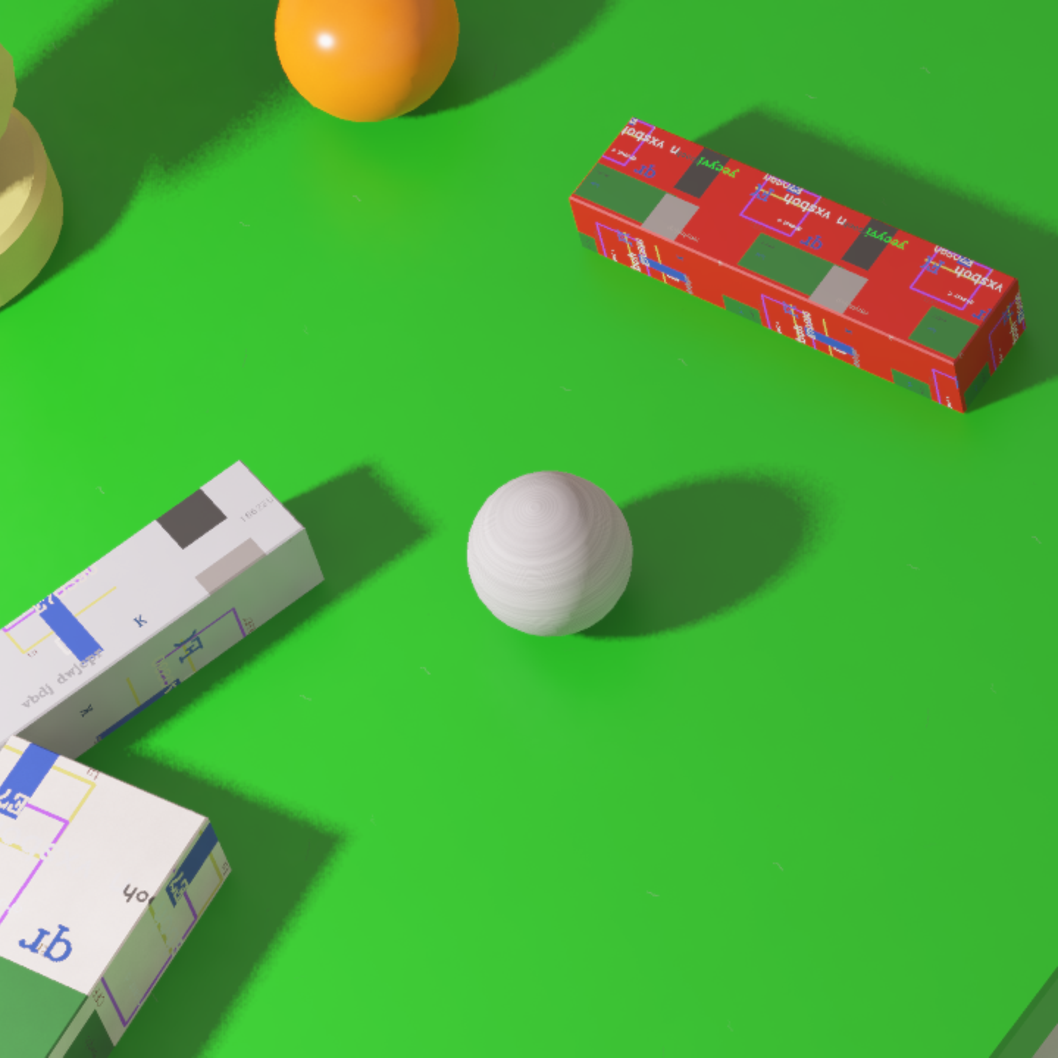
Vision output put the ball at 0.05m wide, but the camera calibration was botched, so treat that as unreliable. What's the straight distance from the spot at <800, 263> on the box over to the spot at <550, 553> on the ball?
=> 0.17m
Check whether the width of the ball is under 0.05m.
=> no
